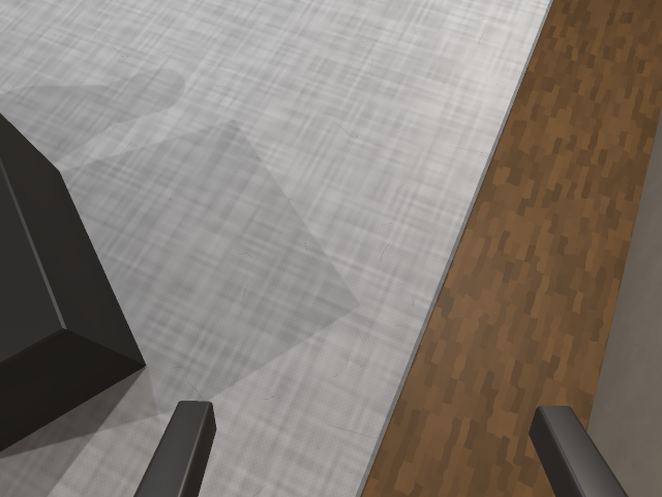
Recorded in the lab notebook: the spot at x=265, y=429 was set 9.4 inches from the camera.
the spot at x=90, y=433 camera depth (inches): 9.5
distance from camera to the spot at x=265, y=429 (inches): 9.4
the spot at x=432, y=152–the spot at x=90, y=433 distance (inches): 10
